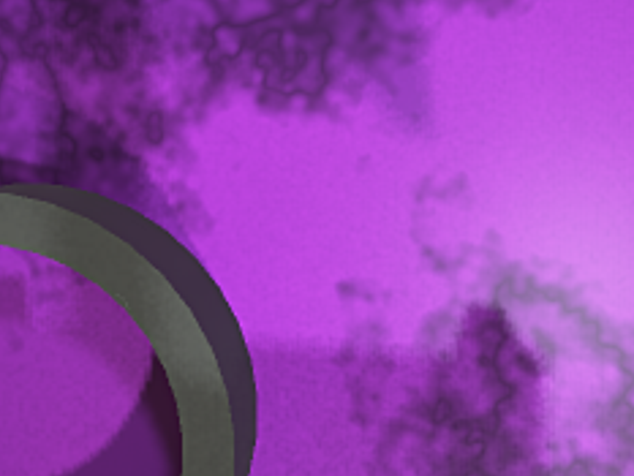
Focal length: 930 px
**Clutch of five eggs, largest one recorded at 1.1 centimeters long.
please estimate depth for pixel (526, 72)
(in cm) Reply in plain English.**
Approximately 18 centimeters.

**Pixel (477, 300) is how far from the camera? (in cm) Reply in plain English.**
Depth: 18.7 centimeters.

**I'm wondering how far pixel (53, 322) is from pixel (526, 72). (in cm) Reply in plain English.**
About 11.1 centimeters, straight-line.

